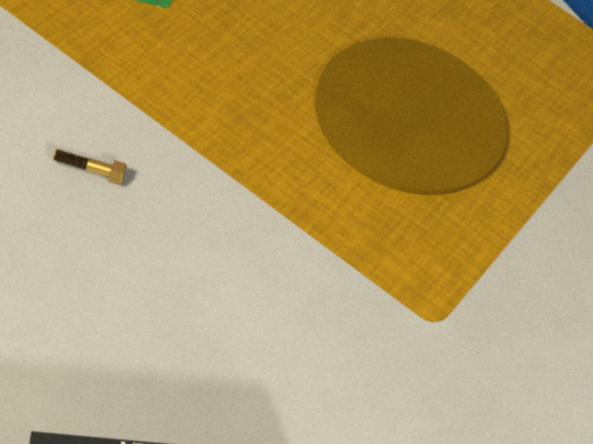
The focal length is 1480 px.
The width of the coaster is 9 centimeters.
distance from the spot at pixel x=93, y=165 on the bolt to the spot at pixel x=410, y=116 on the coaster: 15 centimeters.
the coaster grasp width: 9 centimeters.
